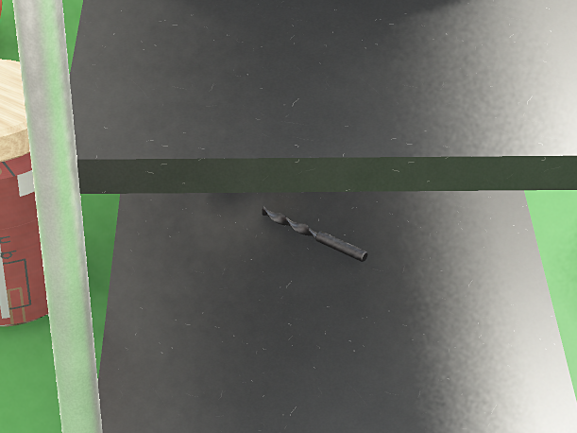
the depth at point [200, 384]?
61.4 centimetres
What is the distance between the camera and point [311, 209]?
71 centimetres
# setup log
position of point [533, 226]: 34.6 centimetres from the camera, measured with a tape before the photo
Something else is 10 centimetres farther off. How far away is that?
44.6 centimetres
